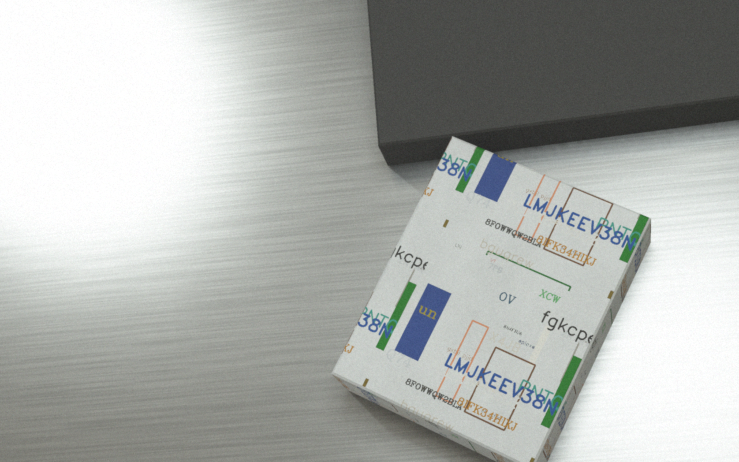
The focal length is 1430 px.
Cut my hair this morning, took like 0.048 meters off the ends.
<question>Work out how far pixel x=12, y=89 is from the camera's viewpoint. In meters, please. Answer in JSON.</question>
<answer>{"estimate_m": 0.587}</answer>
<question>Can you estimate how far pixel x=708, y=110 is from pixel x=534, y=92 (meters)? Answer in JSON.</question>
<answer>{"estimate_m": 0.063}</answer>
